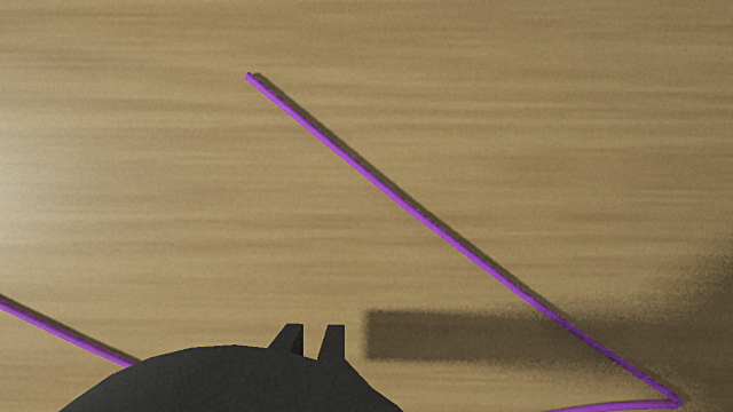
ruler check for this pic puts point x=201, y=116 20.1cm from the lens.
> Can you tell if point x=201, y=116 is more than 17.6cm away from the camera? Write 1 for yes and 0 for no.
1
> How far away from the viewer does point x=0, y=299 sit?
Depth: 20.7cm.
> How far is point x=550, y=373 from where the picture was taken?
That's 20.6cm.
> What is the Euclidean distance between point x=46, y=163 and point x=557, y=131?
24.7cm
